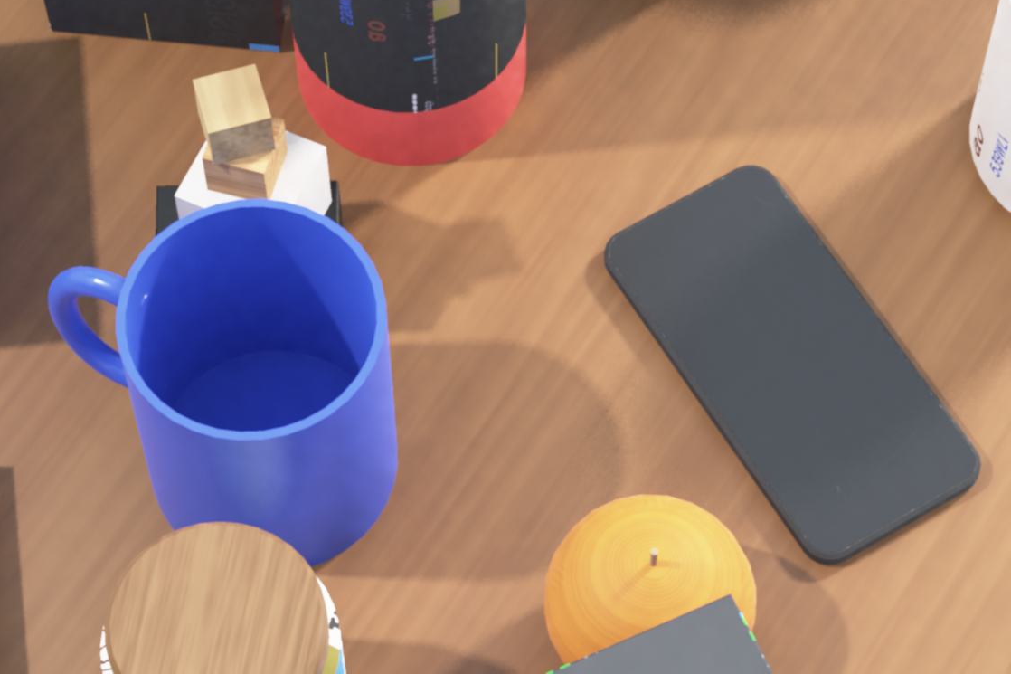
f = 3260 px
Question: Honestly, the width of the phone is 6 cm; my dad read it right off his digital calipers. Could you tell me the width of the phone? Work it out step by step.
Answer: Actual size ≈ 6.0 cm, as given
Answer: 6.0 cm
